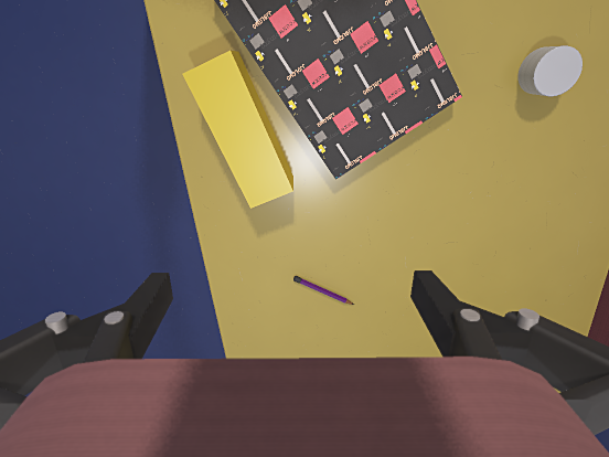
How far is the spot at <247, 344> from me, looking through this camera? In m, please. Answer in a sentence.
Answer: It's roughly 0.548 m from the lens.
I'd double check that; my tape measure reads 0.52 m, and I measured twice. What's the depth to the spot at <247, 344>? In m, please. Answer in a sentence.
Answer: That's 0.52 m.
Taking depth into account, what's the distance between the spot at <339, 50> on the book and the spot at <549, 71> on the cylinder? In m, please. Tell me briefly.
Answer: 0.201 m
